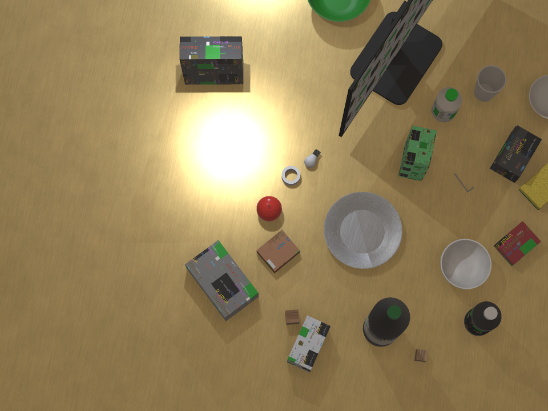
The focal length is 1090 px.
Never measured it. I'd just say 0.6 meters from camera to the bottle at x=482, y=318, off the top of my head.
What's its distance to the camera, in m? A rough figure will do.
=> The bottle at x=482, y=318 sits about 2.6 meters away.
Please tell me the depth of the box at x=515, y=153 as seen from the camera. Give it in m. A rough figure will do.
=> 2.7 meters or so.
